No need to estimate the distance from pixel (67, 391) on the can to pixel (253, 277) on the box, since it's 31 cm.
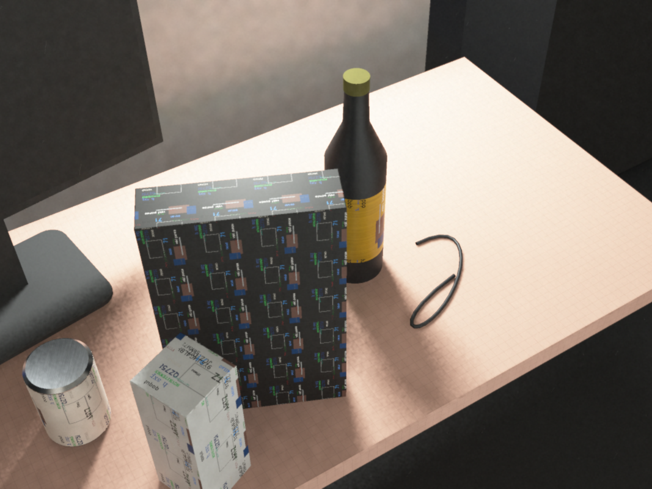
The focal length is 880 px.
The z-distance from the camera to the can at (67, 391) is 120.2 cm.
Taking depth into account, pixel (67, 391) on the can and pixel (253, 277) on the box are 31 cm apart.
